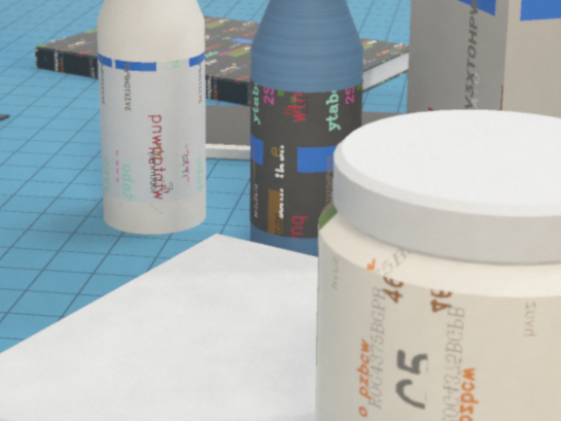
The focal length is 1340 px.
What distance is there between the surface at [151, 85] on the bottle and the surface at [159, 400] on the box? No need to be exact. 0.2 meters
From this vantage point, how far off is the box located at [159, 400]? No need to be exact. 0.41 meters
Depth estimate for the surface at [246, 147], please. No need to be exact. 0.69 meters
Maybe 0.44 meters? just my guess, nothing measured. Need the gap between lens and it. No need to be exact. 0.69 meters
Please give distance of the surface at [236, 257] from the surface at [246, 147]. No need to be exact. 0.18 meters
